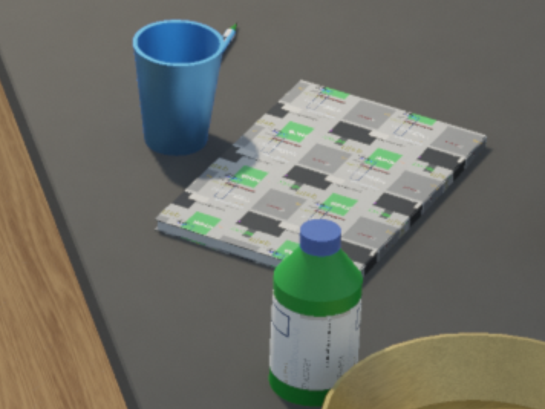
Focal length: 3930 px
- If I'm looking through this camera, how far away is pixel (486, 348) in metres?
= 2.88
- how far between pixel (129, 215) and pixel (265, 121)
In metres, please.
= 0.17
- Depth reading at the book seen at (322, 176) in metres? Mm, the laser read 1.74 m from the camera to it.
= 1.74
